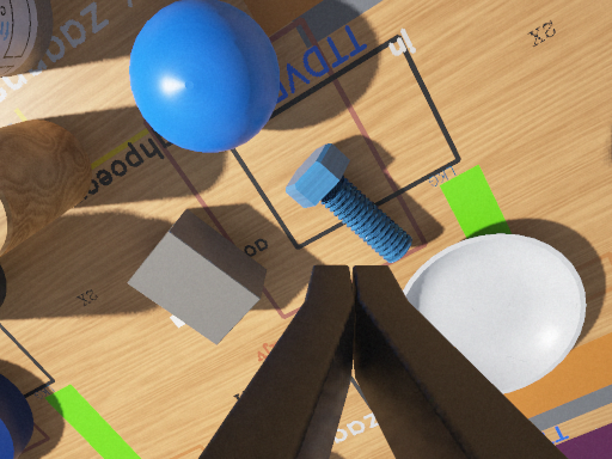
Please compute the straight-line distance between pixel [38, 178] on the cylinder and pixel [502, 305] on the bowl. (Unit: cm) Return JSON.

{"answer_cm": 26.3}

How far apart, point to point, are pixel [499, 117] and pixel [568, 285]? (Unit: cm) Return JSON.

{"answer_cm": 10.5}

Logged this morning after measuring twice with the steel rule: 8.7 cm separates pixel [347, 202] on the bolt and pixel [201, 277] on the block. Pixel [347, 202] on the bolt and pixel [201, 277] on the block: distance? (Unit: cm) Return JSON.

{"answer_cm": 8.7}

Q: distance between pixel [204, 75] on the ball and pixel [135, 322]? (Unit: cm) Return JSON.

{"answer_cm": 18.3}

